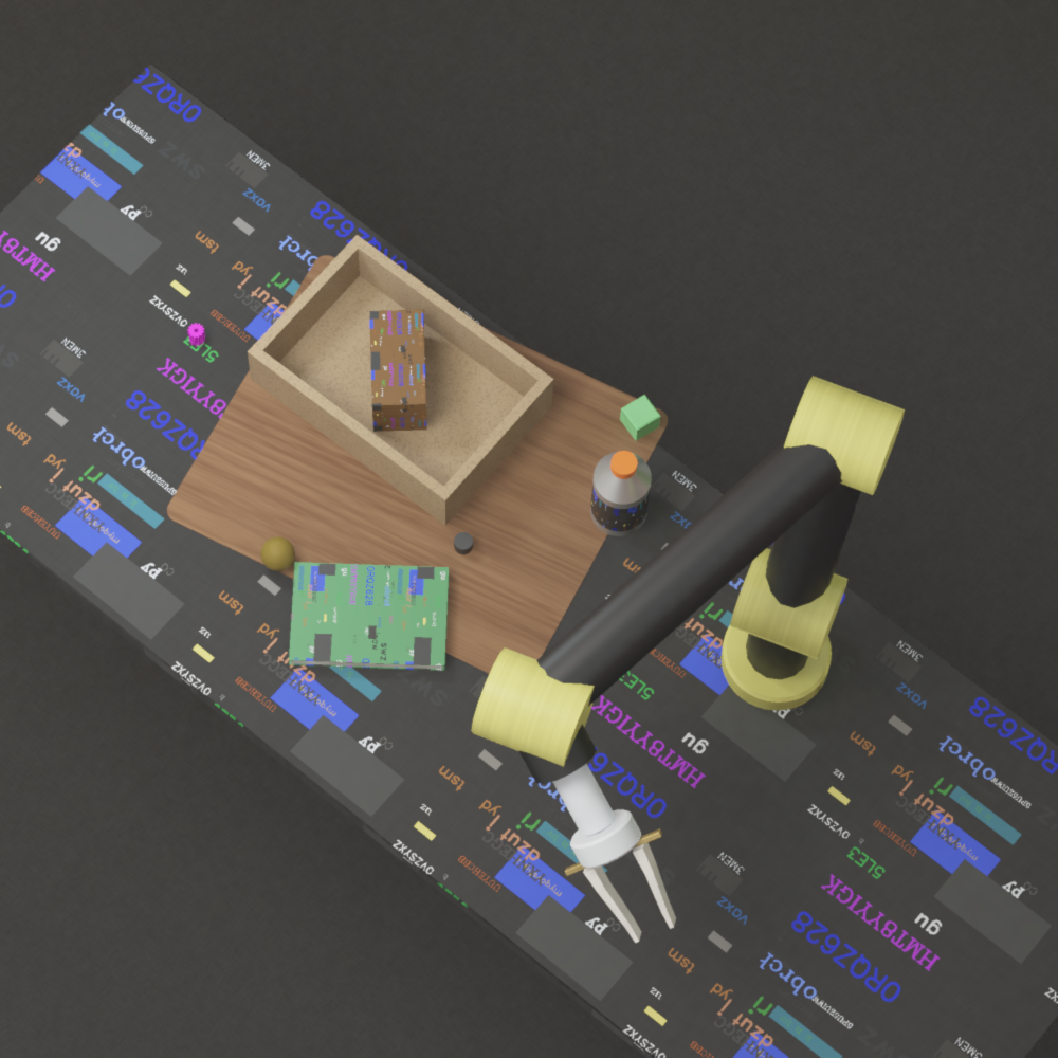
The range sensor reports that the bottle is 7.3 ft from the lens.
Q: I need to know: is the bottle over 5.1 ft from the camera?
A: yes
